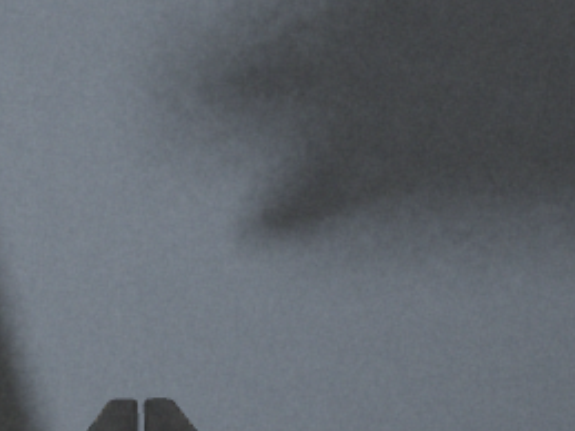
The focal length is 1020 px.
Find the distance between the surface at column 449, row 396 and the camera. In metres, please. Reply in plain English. I'd estimate 0.184 metres.
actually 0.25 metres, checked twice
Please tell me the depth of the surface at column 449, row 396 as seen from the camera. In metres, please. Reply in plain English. It's 0.25 metres.
